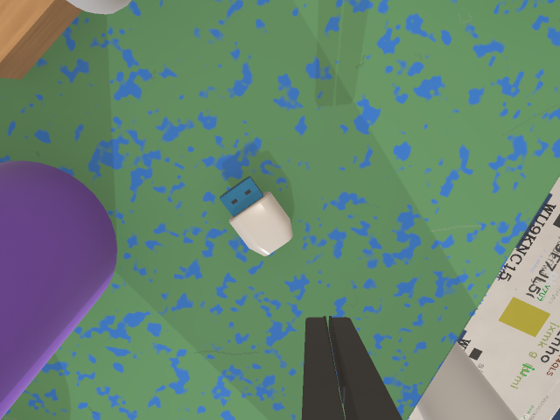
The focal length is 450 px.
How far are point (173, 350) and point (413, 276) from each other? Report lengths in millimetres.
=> approx. 105 mm
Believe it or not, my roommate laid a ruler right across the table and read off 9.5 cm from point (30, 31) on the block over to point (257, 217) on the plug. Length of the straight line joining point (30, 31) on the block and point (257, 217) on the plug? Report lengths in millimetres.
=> 95 mm
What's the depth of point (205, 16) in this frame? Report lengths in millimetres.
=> approx. 160 mm
